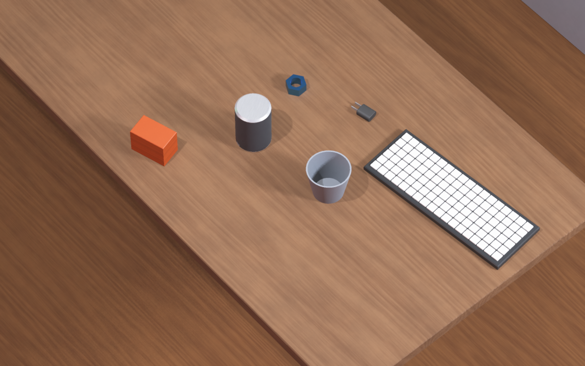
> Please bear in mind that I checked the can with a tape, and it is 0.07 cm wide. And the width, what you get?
About 0.07 meters, going by the photo. Is 0.07 cm a typo?
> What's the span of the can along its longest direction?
0.12 meters
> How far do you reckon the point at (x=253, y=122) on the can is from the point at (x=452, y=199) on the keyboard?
0.43 meters
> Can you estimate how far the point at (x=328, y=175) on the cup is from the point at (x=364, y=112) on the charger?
0.17 meters
